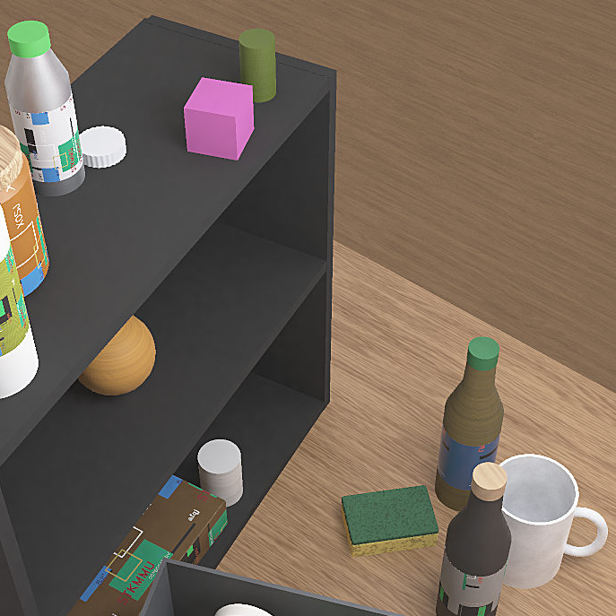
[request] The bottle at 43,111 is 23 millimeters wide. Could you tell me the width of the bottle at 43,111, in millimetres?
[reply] 23 millimeters.
